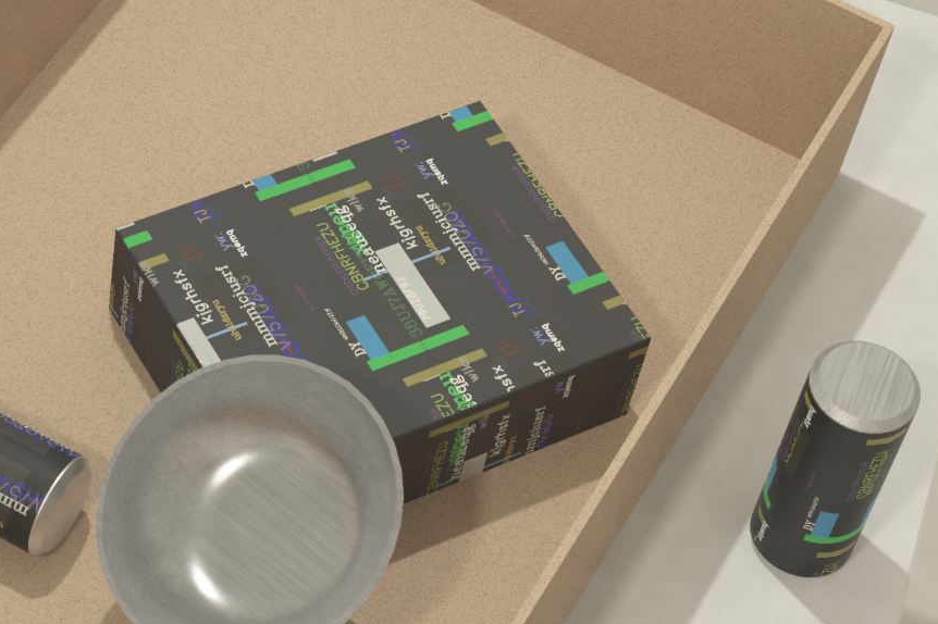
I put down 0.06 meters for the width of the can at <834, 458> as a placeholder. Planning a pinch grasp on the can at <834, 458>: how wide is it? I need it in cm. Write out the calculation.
Depth ~ 147.6 cm
Edges: (783, 436), (883, 482)
Apparent size = sqrt((883 - 783)**2 + (482 - 436)**2) = 110 px
Focal length ~ 3110 px
True size = depth * apparent size / focal length = 147.6 * 110 / 3110 = 5.2 cm
